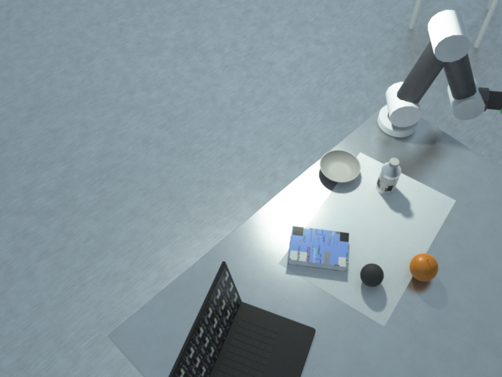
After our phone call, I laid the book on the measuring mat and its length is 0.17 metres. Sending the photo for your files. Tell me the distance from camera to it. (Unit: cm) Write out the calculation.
Physical span ≈ 17.0 cm, as given
Edges: (290, 245), (347, 252)
Span in the image = √((347 - 290)² + (252 - 245)²) = 57 px
Focal length ≈ 580 px
Depth = focal length · physical span / span in the image = 580 · 17.0 / 57 = 173.0 cm
